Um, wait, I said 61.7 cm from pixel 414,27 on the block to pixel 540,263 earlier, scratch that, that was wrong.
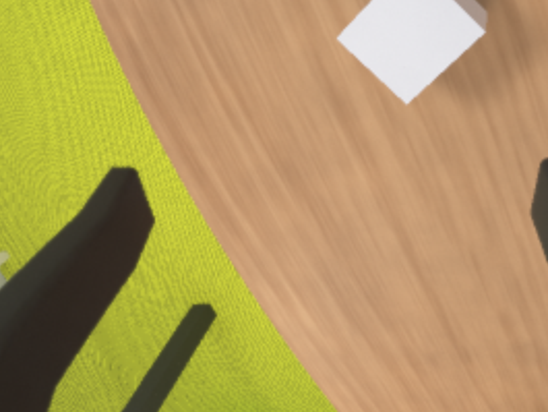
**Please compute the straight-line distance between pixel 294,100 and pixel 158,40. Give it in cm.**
approx. 9.3 cm

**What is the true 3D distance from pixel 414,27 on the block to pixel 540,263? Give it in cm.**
approx. 17.3 cm

